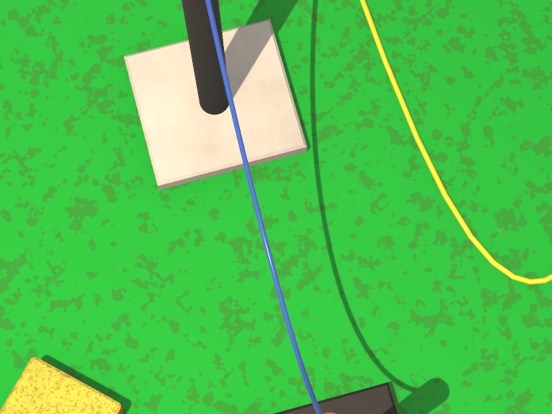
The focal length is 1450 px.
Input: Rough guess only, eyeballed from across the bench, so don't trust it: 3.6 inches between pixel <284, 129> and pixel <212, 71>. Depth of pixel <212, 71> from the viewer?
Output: Roughly 37.8 inches.
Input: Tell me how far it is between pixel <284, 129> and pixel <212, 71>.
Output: It's about 3.9 inches.
